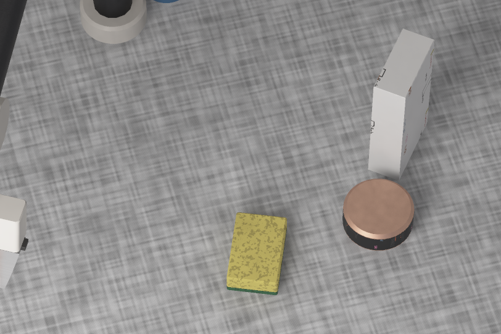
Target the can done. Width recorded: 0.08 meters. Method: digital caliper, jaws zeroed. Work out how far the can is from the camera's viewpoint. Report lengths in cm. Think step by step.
Real span = 8.0 cm (as stated)
Edges: (343, 211), (413, 217)
Apparent span = sqrt((413 - 343)^2 + (217 - 211)^2) = 70 px
Focal length: about 3330 px
Depth = focal length * real span / apparent span = 3330 * 8.0 / 70 = 380.6 cm
